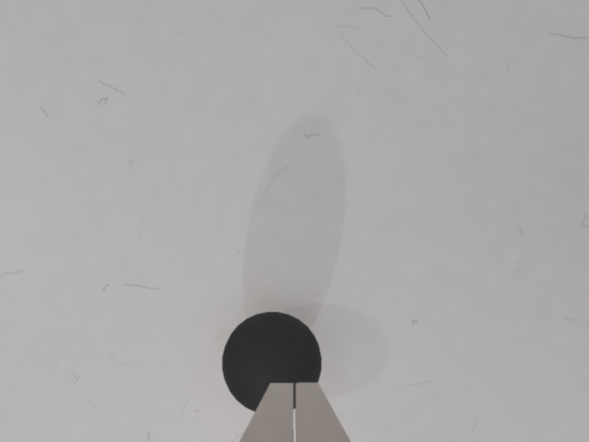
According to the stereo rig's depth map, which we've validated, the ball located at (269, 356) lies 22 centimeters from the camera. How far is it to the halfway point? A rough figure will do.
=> 11 centimeters
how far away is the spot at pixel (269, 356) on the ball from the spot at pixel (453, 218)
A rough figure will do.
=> 11 centimeters
